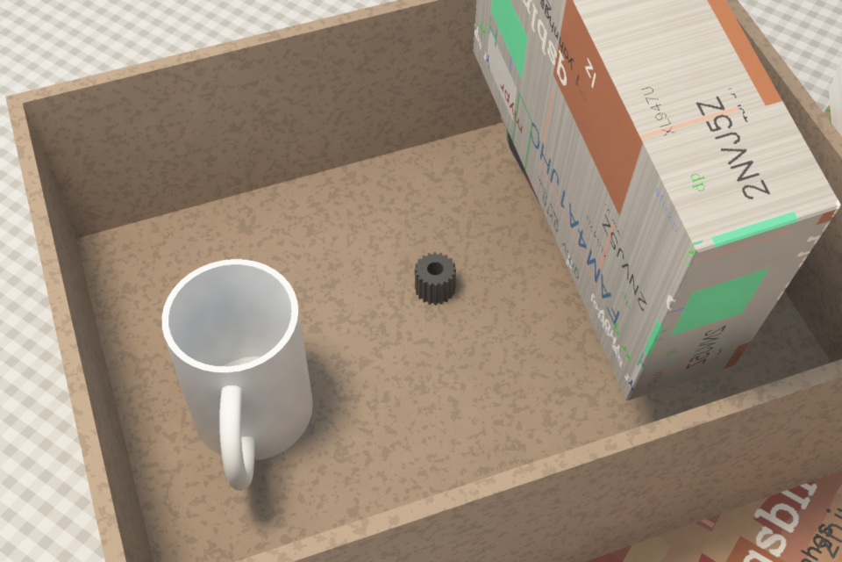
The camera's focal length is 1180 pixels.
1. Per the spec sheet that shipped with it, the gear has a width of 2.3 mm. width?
It looks closer to 2.3 cm, so I'd double-check that 2.3 mm.
